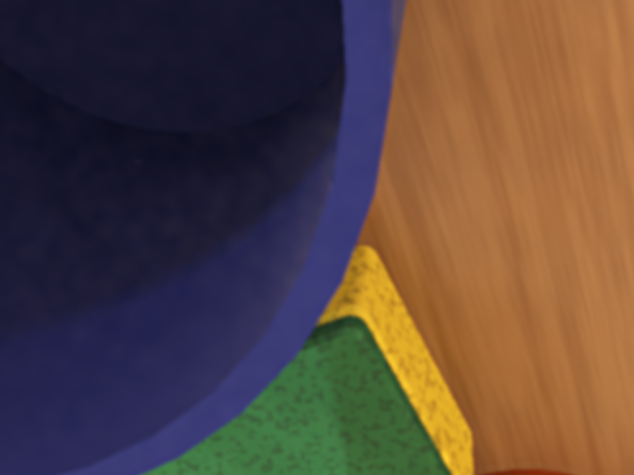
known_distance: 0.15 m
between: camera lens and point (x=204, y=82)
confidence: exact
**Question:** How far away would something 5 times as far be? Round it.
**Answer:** 0.75 m

